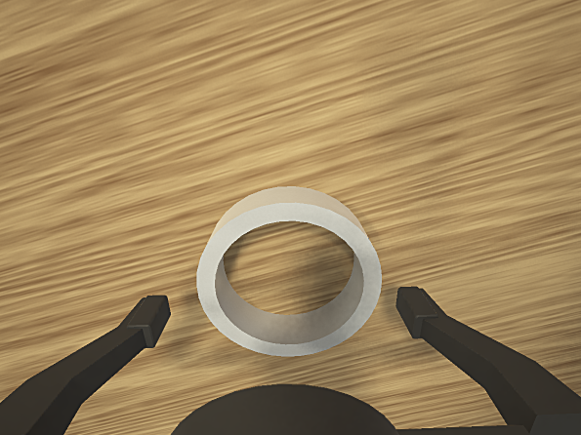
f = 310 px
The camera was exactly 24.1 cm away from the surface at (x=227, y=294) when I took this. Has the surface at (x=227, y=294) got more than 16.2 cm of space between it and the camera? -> yes
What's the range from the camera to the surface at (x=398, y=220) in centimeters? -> 23.4
